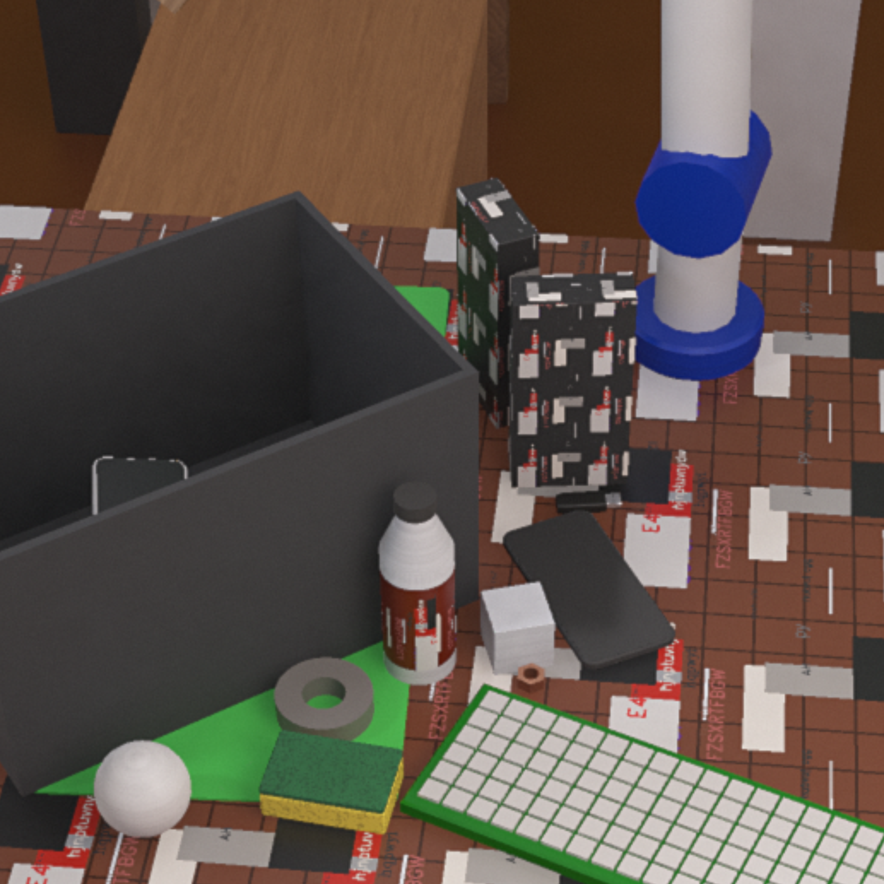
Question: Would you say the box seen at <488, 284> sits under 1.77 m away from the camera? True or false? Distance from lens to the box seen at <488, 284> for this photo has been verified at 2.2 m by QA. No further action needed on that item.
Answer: False.

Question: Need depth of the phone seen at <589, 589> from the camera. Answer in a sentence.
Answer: The z-distance from the camera to the phone seen at <589, 589> is 2.13 m.

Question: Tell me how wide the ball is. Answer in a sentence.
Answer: For the ball, the width is 0.08 m.

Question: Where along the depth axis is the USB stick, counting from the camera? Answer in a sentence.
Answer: Relative to the camera, the USB stick sits at a depth of 2.21 m.

